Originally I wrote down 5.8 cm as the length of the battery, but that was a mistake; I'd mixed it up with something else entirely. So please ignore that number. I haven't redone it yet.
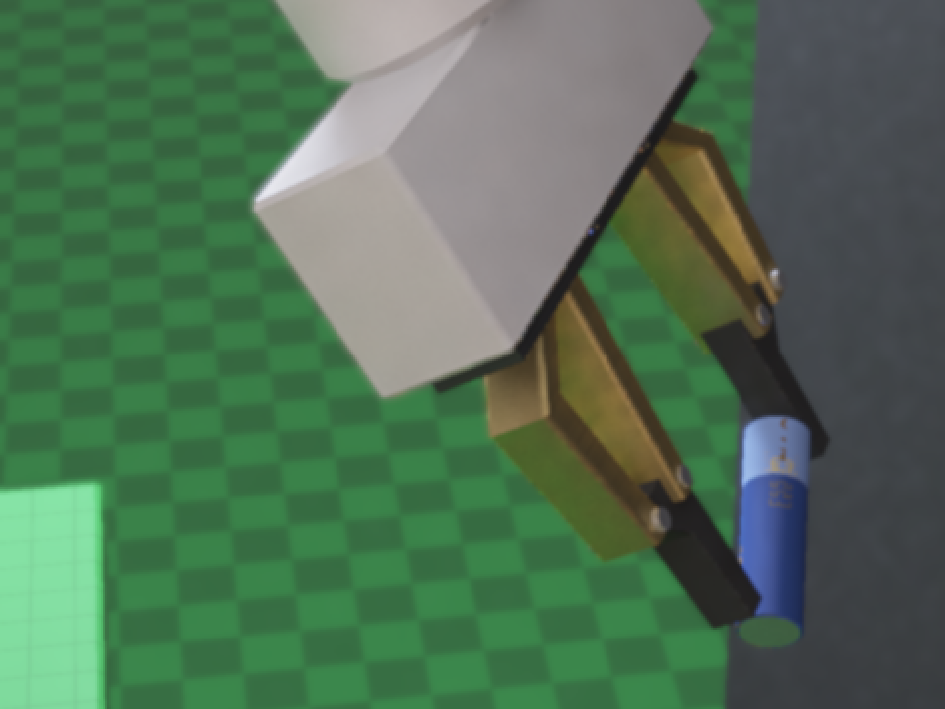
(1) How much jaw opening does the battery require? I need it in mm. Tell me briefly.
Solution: Something like 14 mm.
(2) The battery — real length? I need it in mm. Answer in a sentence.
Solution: My estimate is 51 mm.
